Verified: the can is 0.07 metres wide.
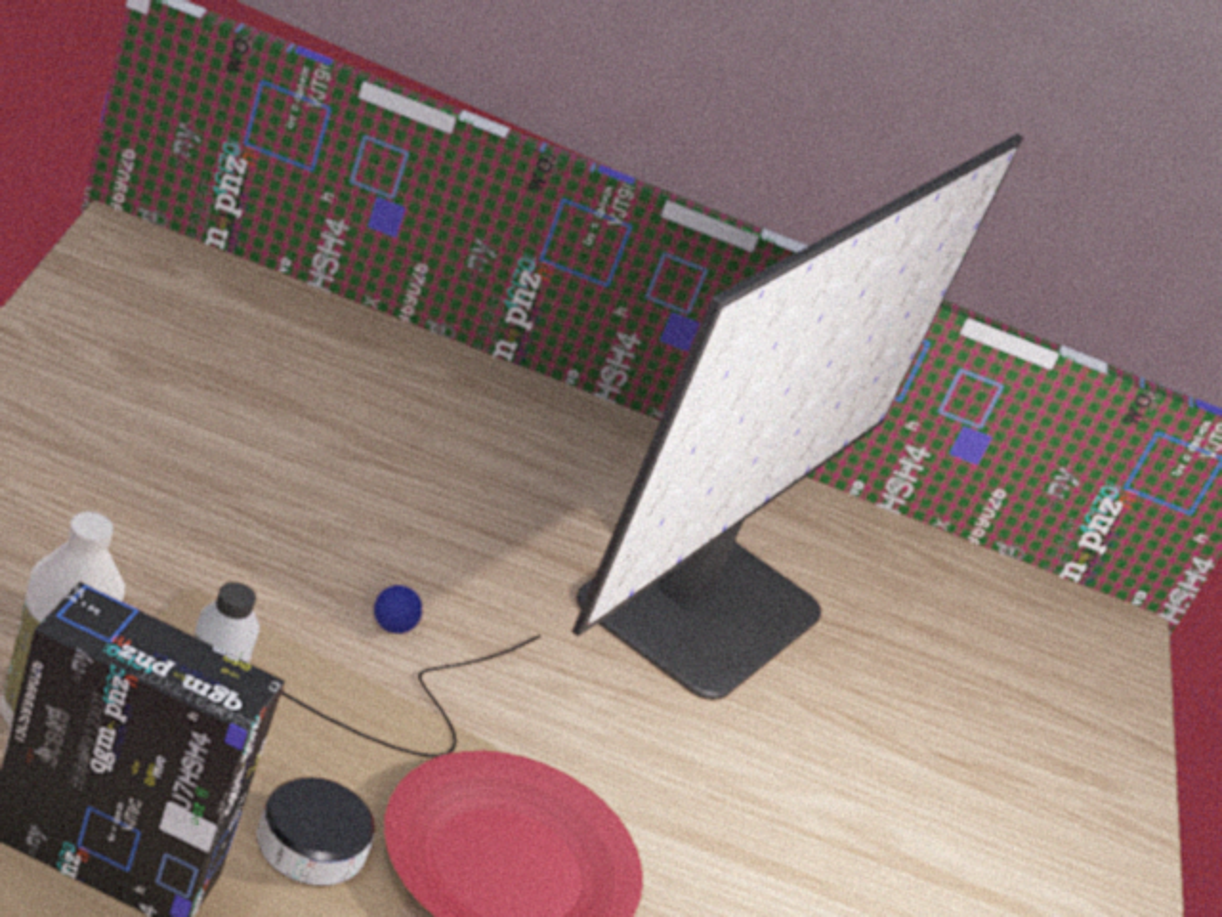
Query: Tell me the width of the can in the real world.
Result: 0.07 metres
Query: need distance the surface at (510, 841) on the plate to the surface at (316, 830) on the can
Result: 0.15 metres
